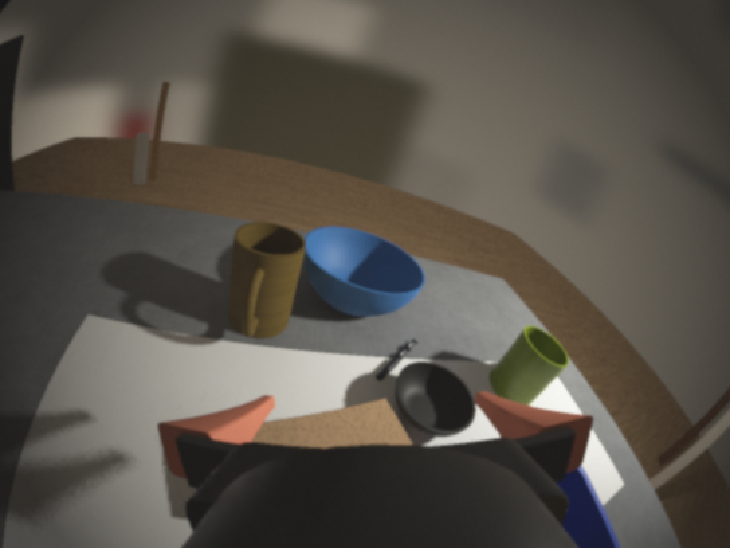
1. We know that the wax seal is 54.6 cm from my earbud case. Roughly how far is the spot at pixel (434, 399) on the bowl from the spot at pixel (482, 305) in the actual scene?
29.5 cm
